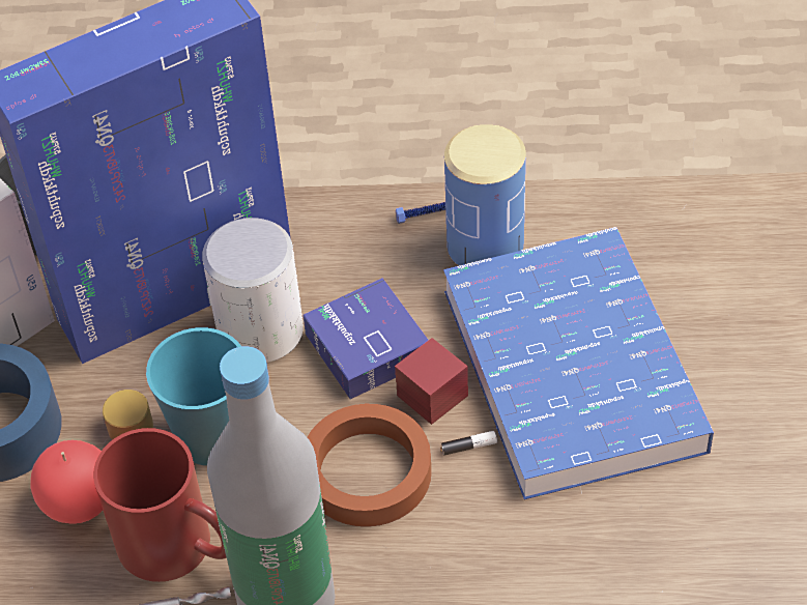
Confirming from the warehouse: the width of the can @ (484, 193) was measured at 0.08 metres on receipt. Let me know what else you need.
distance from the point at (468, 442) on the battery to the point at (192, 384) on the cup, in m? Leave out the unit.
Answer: 0.29
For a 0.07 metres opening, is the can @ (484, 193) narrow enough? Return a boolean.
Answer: false
